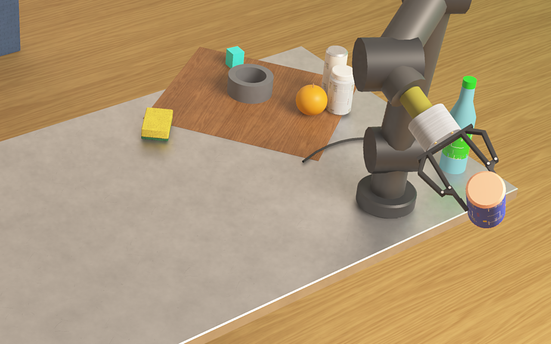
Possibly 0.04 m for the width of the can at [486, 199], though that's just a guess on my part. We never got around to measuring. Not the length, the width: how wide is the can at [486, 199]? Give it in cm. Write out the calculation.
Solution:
Distance from the camera ≈ 203.5 cm
Edge pixels: (466, 199), (505, 199)
Size in pixels = 505 − 466 = 39 px
Focal length ≈ 1220 px
True size = distance from the camera × size in pixels ÷ focal length = 203.5 × 39 ÷ 1220 = 6.5 cm
